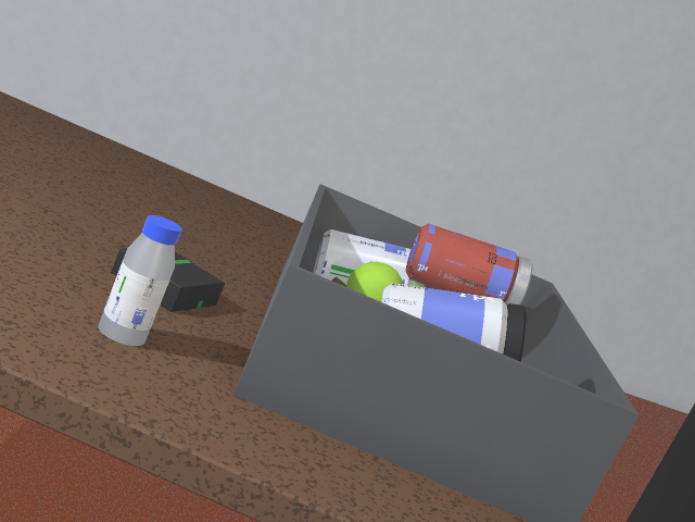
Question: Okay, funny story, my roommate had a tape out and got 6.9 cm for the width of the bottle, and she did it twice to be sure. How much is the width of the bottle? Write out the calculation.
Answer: Actual size ≈ 6.9 cm (your figure)
There's nothing to calculate: the width is 6.9 cm.
